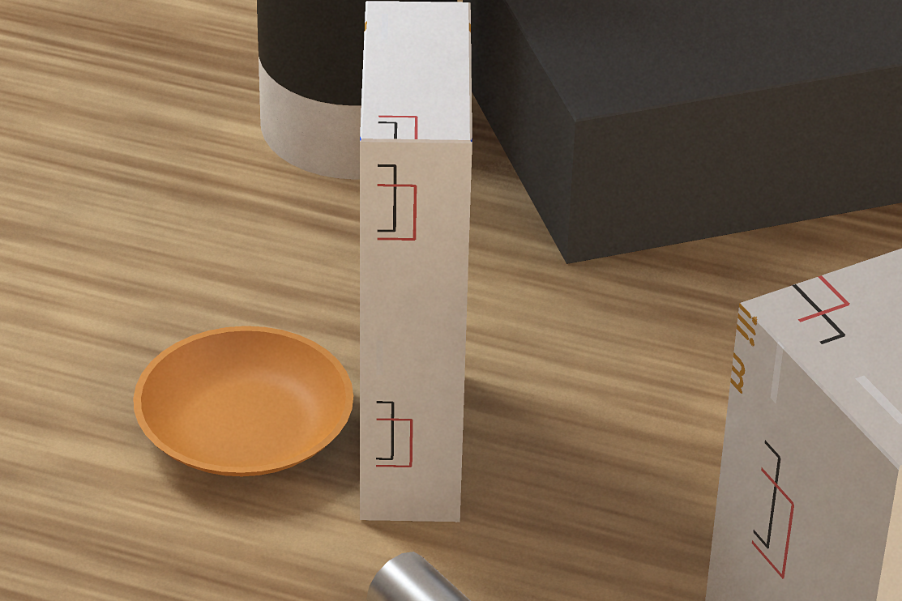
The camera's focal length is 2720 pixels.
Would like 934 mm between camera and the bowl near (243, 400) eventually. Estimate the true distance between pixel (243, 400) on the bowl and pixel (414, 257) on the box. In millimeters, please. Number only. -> 156
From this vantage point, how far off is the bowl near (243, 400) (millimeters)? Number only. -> 1083
